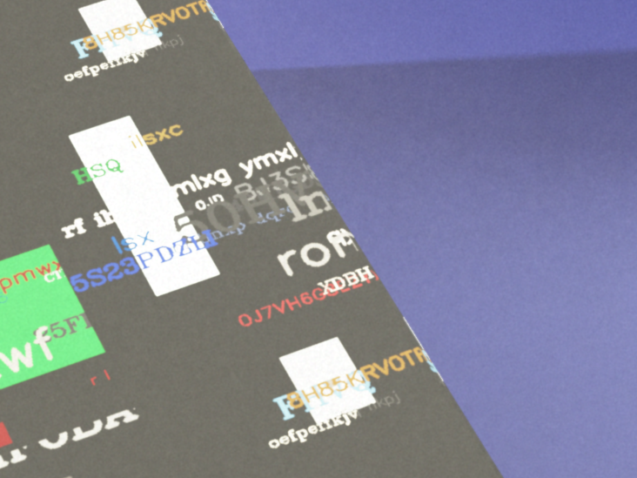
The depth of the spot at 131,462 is 32.3cm.
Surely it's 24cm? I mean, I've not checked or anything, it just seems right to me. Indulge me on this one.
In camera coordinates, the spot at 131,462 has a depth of 32.3cm.
